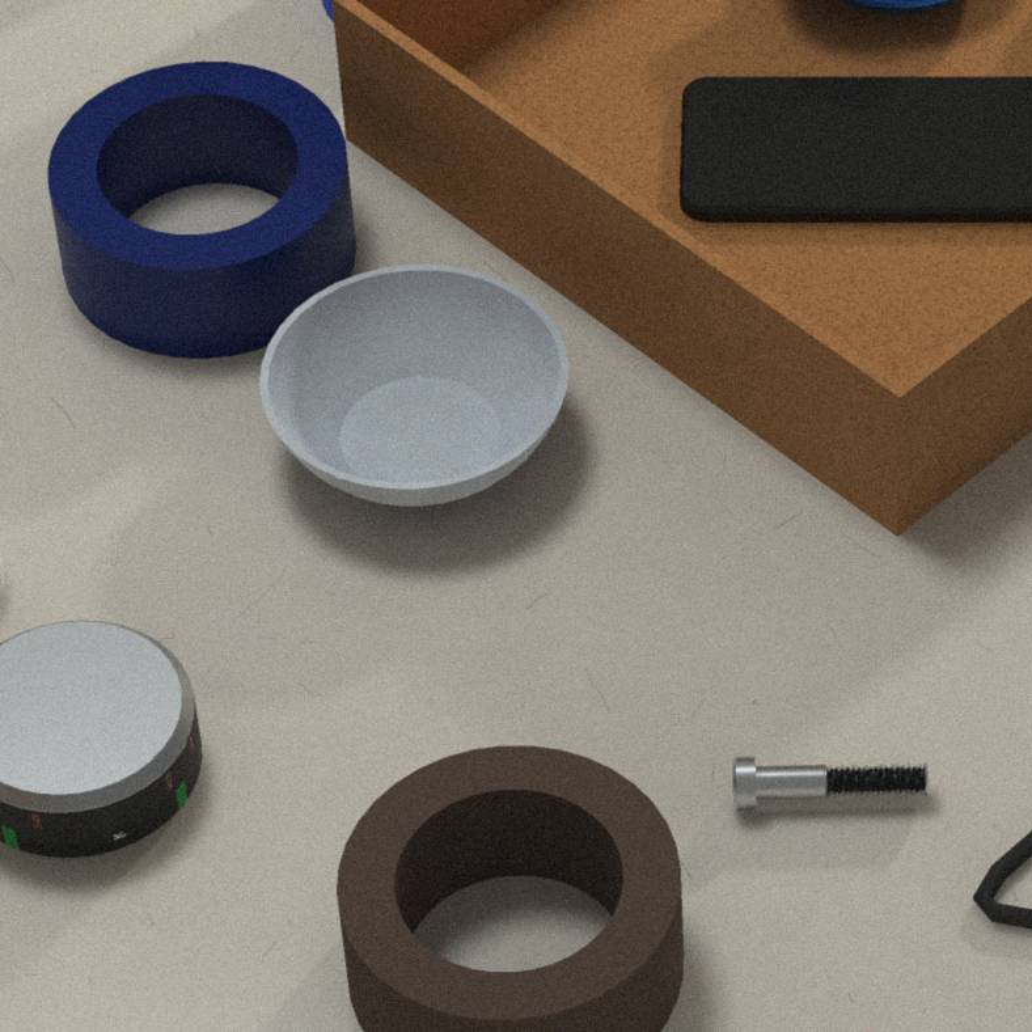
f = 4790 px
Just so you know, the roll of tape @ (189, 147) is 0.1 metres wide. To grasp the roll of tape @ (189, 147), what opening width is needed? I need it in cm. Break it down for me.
Physical size = 10.0 cm (your figure)
There's nothing to calculate: the width is 10.0 cm.
